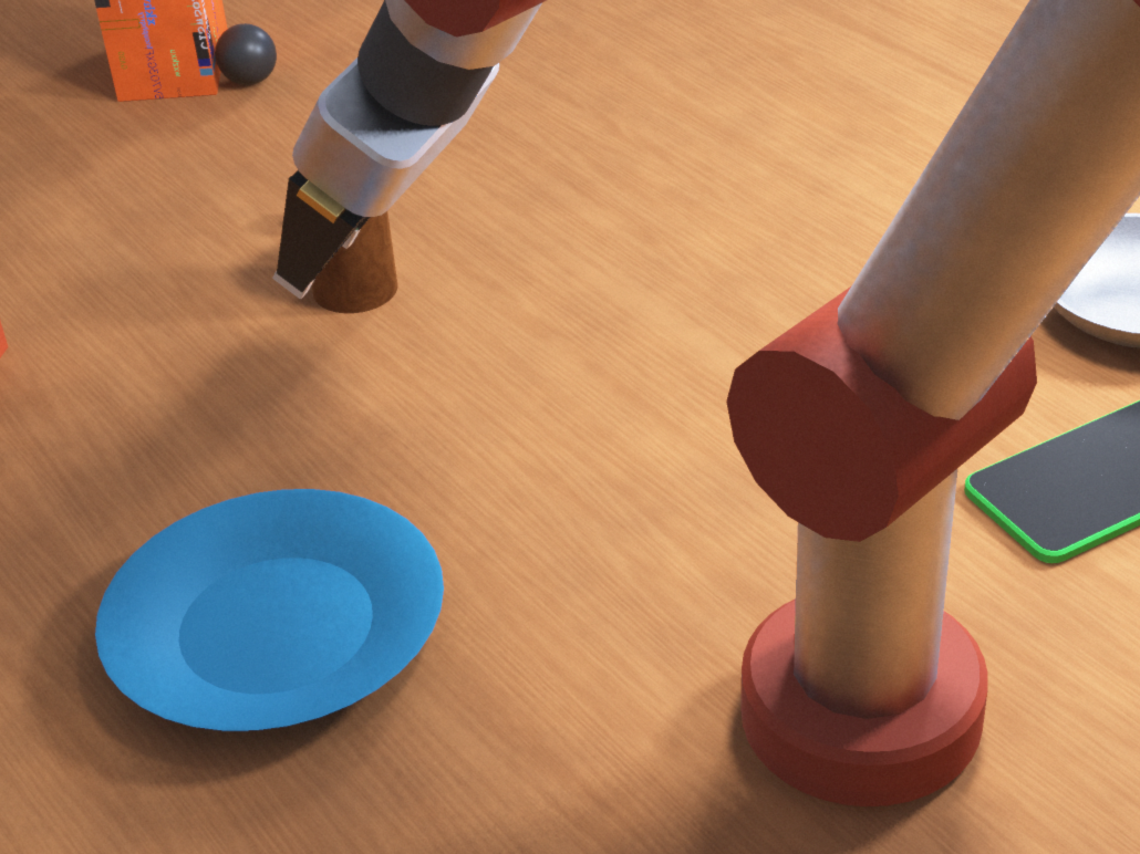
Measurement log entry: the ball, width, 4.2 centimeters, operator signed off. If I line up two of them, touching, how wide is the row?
8.4 centimeters

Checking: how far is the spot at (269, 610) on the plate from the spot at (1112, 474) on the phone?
Approximately 43.7 centimeters

